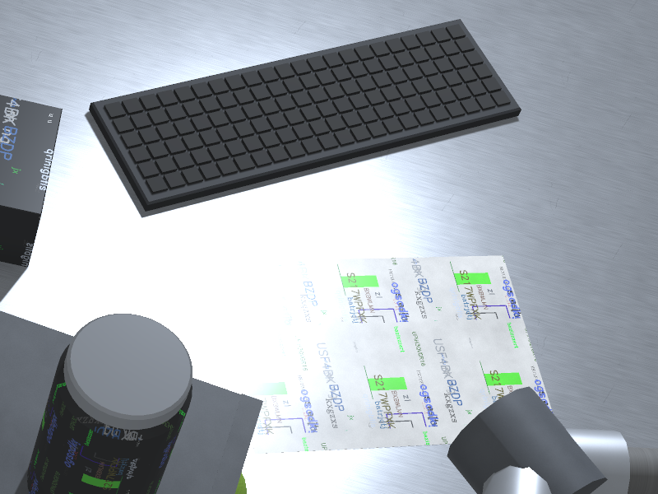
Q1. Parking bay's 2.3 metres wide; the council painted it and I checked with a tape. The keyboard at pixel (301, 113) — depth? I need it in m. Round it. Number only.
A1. 2.1

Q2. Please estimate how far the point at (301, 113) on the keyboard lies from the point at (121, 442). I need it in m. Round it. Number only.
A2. 0.9

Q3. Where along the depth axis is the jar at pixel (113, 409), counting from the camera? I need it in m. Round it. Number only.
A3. 1.3

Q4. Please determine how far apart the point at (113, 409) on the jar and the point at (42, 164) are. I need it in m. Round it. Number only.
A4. 0.7

